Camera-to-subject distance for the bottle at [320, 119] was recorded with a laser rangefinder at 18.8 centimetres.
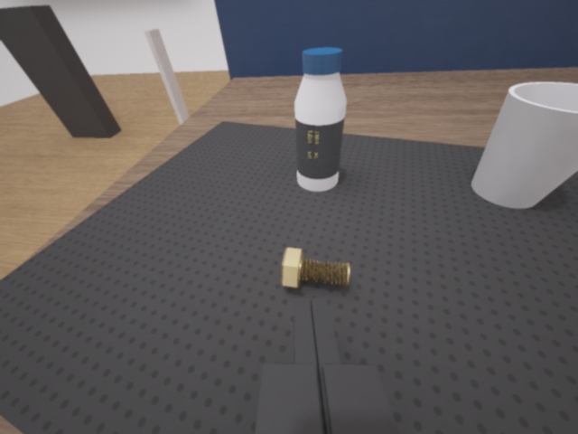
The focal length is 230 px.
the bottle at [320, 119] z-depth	18.8 centimetres
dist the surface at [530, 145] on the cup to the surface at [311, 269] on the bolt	18.9 centimetres
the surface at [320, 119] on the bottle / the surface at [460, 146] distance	21.9 centimetres
